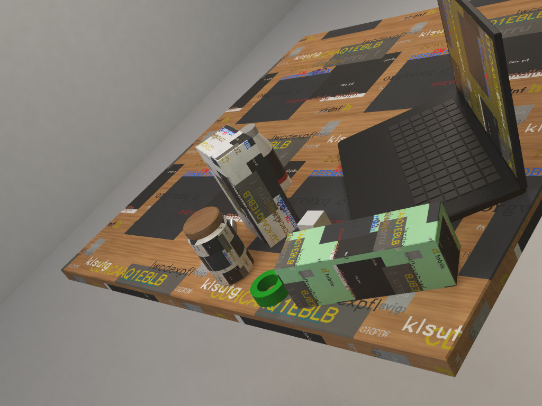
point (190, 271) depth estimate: 1028mm
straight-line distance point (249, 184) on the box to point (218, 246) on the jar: 101mm
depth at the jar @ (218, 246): 899mm
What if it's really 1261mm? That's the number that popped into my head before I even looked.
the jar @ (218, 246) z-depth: 899mm
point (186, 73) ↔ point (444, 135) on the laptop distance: 3375mm
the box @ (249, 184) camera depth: 924mm
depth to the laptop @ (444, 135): 965mm
